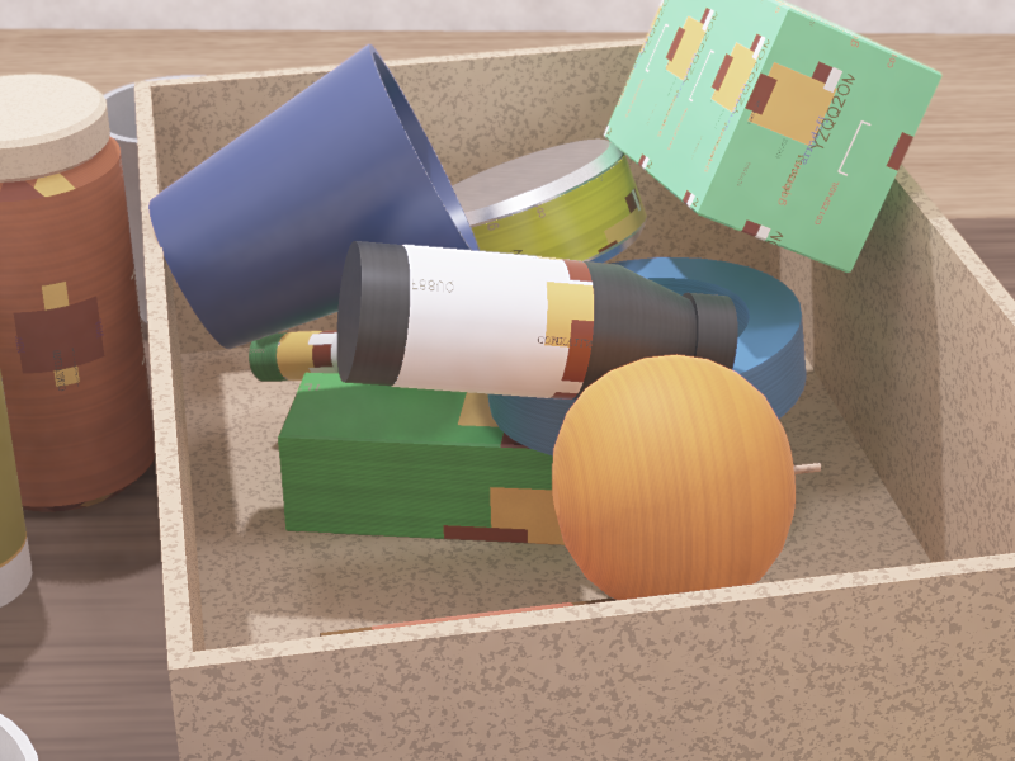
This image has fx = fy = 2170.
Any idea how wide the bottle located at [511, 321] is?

4.3 centimetres.

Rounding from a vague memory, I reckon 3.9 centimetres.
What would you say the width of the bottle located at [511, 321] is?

4.3 centimetres.

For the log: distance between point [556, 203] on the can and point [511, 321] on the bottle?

12.1 centimetres.

